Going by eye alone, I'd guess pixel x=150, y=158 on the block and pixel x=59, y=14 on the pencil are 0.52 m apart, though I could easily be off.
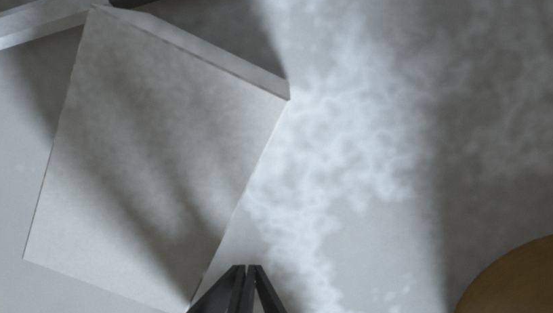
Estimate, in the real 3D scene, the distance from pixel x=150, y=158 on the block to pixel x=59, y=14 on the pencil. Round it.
Looks like 0.04 m.
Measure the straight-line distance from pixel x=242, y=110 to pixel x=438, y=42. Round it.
Straight line: 0.06 m.
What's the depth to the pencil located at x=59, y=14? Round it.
It's 0.08 m away.
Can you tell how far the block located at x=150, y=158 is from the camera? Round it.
Approximately 0.07 m.
